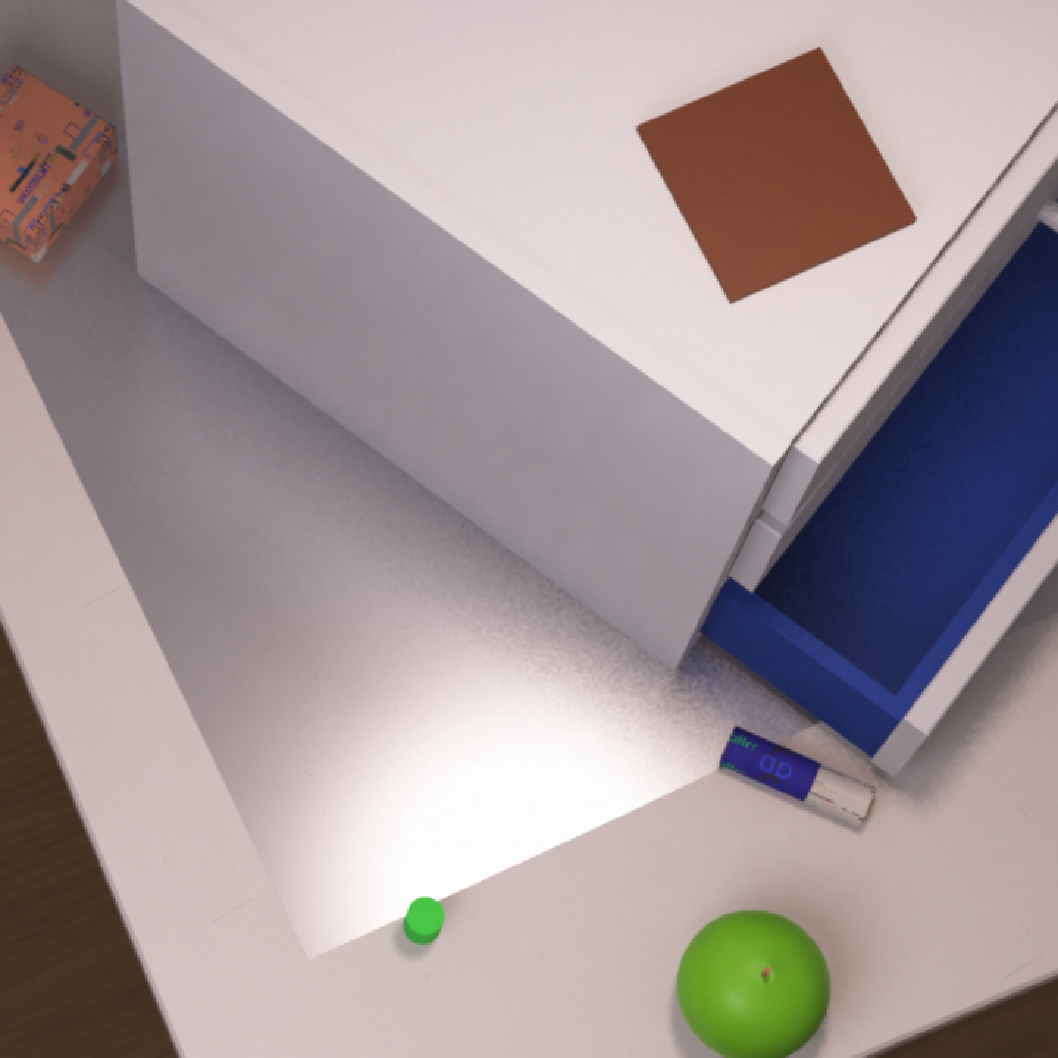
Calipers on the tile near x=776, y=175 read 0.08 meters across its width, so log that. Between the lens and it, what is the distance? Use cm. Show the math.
Actual size = 8.0 cm (from the question)
Endpoints: (682, 215), (869, 133)
Apparent size = √((869 - 682)² + (215 - 133)²) = 204 px
Focal length ≈ 3320 px
Distance = focal length · actual size / apparent size = 3320 · 8.0 / 204 = 130.2 cm
